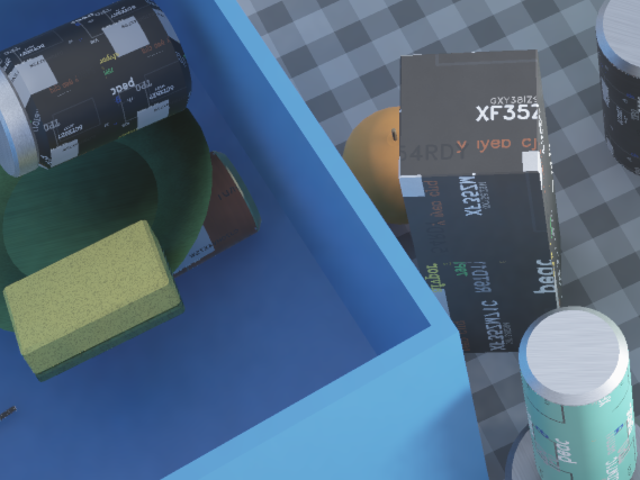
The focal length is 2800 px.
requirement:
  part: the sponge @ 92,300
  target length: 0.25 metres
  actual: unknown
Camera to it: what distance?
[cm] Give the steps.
Physical span ≈ 8.9 cm
Edge pixels: (17, 338), (167, 263)
Apparent span = √((167 − 17)² + (338 − 263)²) = 168 px
Depth = focal length × physical span / apparent span = 2800 × 8.9 / 168 = 148.3 cm
